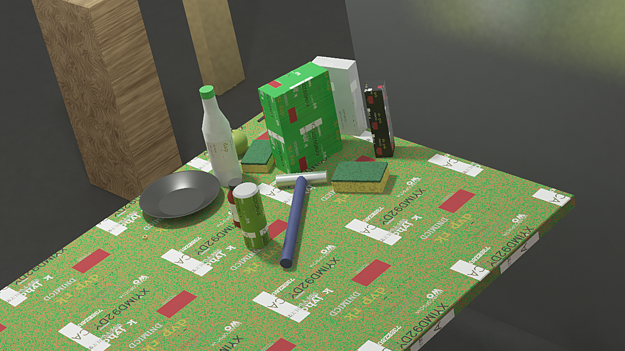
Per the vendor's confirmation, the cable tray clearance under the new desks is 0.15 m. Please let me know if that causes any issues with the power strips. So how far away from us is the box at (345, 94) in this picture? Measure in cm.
Seen from the camera, the box at (345, 94) lies at a depth of 287 cm.
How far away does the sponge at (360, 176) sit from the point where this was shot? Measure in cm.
Along the camera's viewing axis, the sponge at (360, 176) is 273 cm out.
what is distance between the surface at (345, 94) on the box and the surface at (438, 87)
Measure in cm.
The 3D distance between the surface at (345, 94) on the box and the surface at (438, 87) comes to 36 cm.
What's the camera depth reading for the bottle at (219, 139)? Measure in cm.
The range from the camera to the bottle at (219, 139) is 278 cm.
